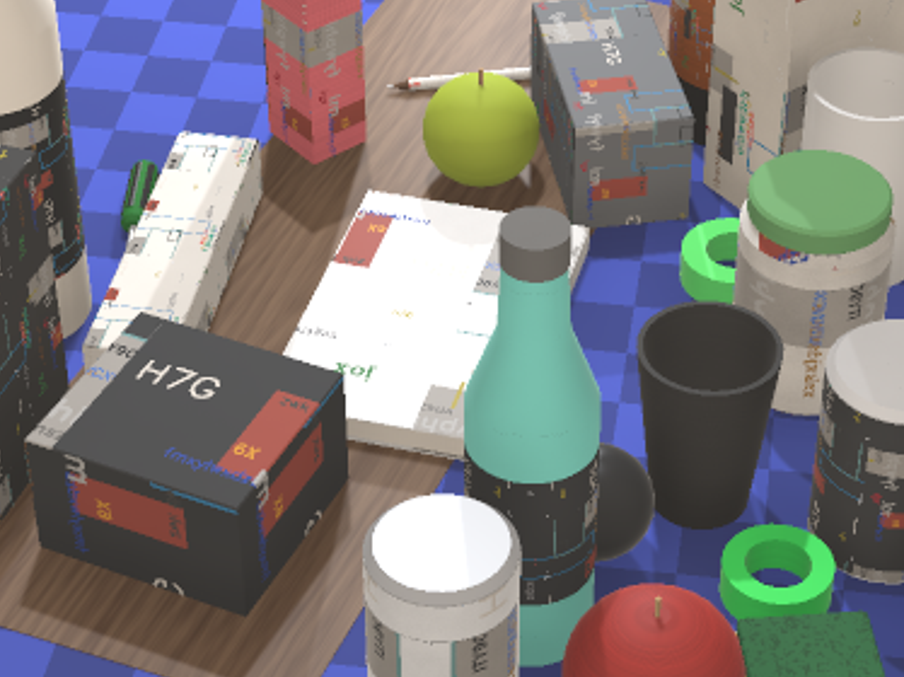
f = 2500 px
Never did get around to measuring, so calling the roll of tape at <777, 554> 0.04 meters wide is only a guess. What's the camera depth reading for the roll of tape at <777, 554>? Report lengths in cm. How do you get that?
Physical size: about 5.3 cm
Opposite edges: (721, 571), (832, 571)
Size in pixels = 832 - 721 = 111 px
Distance from the camera = focal length * physical size / size in pixels = 2500 * 5.3 / 111 = 119.4 cm
